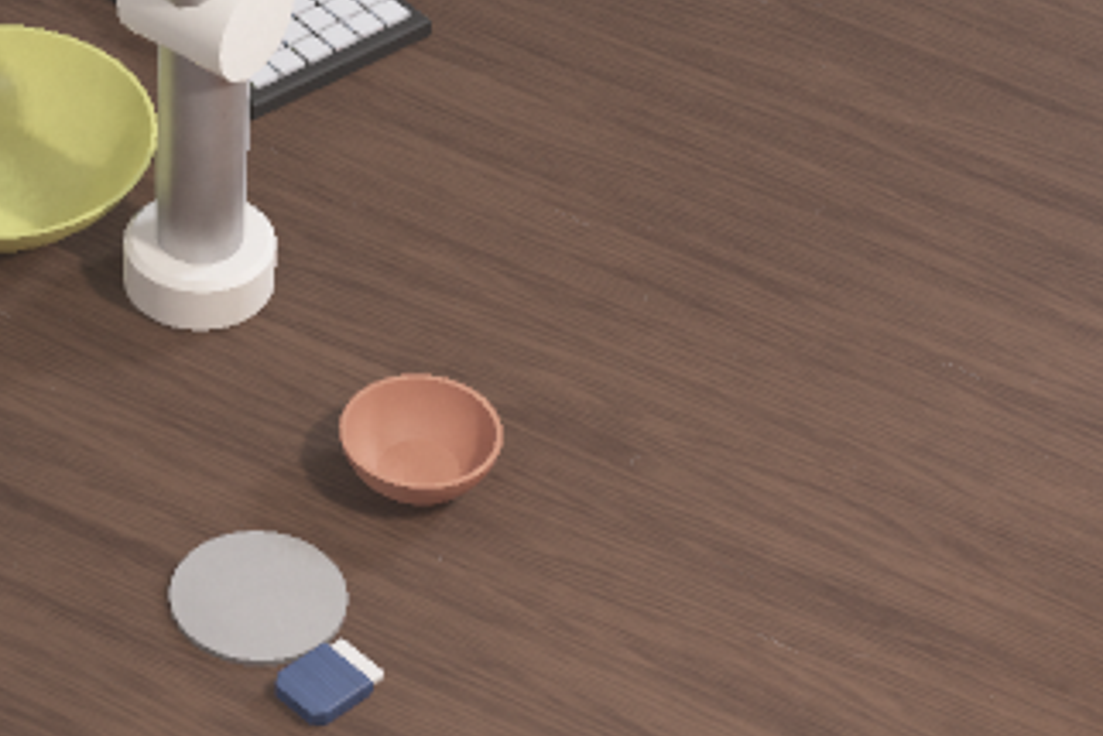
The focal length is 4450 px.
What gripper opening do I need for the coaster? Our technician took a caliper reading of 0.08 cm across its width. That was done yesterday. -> It looks closer to 0.08 m, so I'd double-check that 0.08 cm.
